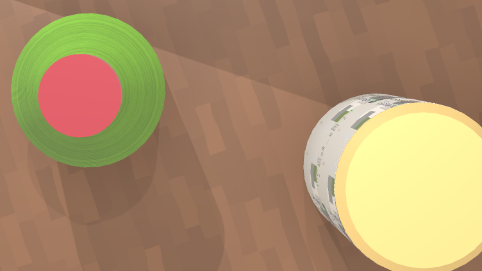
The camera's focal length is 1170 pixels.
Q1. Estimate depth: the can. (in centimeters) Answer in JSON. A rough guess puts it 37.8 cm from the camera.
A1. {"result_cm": 49.5}

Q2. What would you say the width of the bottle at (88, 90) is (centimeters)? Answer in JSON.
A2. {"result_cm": 6.2}

